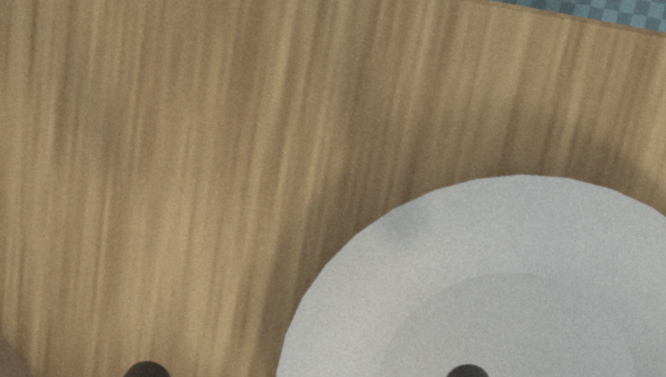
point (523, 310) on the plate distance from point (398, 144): 7.1 centimeters
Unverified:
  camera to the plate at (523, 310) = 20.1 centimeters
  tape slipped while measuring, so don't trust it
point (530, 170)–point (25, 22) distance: 17.3 centimeters
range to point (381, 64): 18.2 centimeters
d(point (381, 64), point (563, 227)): 7.8 centimeters
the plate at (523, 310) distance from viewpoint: 19.1 centimeters
